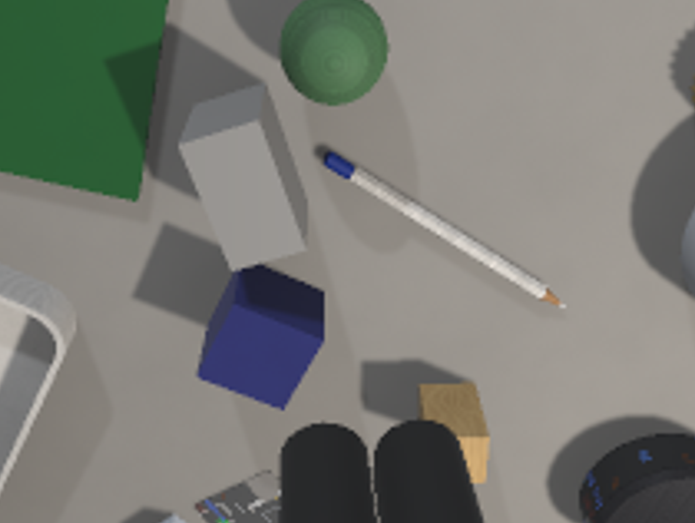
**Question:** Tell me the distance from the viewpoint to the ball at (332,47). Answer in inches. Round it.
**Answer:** Roughly 12 inches.

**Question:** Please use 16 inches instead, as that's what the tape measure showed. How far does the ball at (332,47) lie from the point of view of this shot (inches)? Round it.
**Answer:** 16 inches.

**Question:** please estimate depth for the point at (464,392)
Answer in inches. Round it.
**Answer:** Roughly 22 inches.

